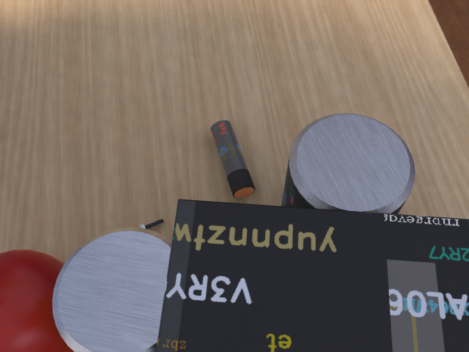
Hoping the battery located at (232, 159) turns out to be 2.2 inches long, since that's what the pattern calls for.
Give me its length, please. I make the battery located at (232, 159) about 2.7 inches.
